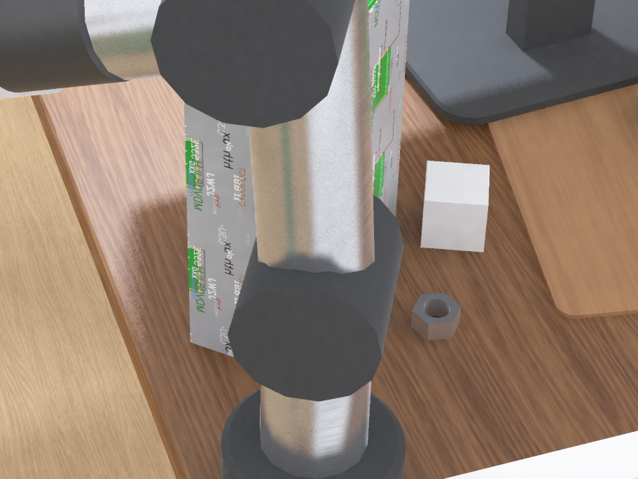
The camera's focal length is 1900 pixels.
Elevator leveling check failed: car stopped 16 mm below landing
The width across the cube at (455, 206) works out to 40 mm.
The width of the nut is 28 mm.
